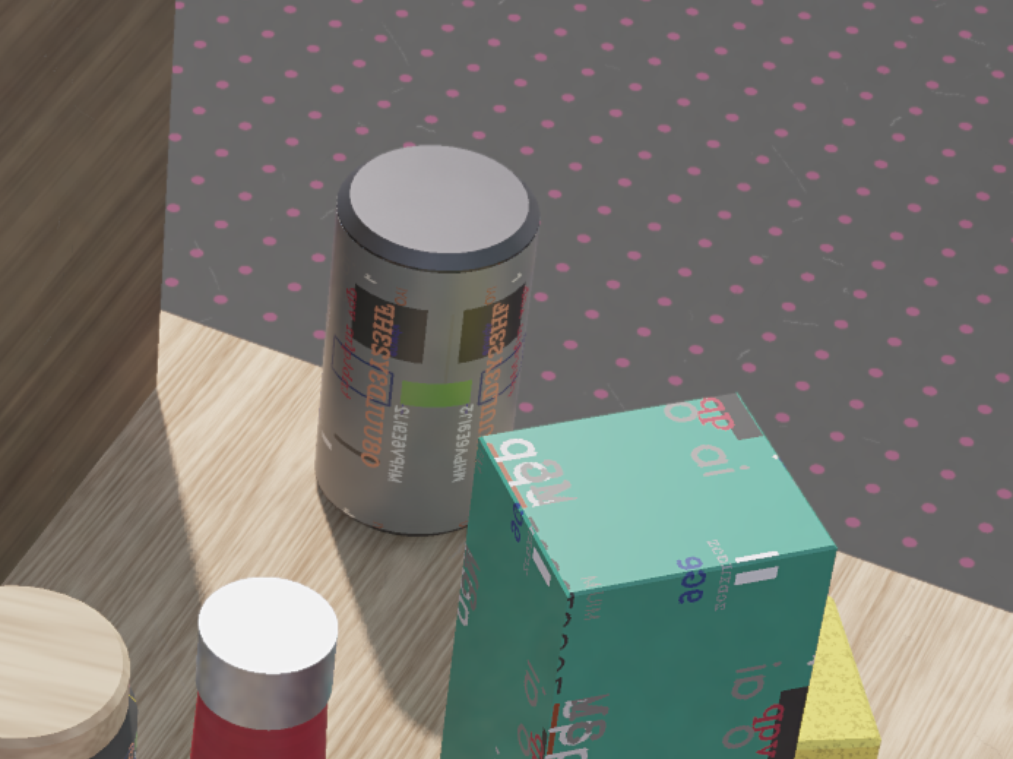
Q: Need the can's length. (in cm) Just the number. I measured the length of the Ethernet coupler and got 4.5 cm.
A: 13
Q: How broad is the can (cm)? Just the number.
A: 6
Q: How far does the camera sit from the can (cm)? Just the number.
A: 123
